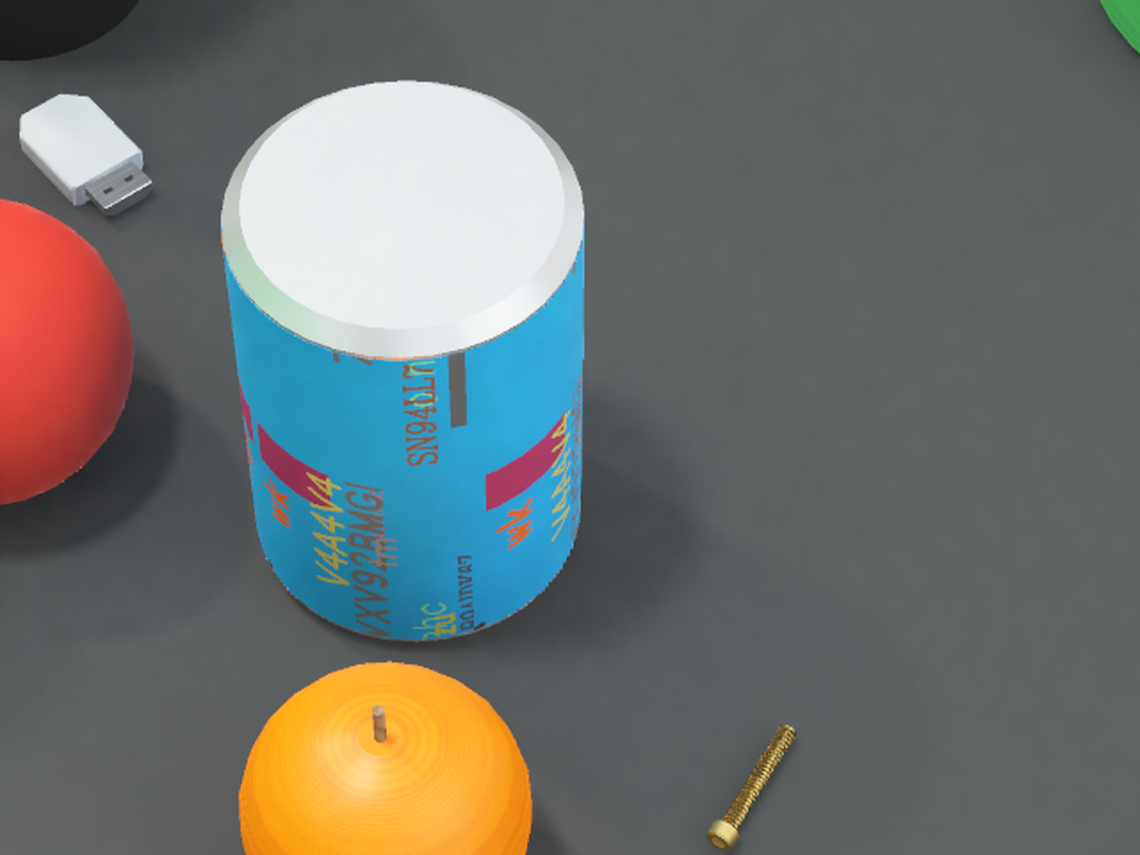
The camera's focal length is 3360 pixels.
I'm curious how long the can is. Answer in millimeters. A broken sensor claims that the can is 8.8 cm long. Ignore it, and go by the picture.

126 millimetres

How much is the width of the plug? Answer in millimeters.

22 millimetres

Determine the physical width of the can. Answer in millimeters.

72 millimetres

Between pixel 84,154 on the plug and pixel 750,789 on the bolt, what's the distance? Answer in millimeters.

239 millimetres

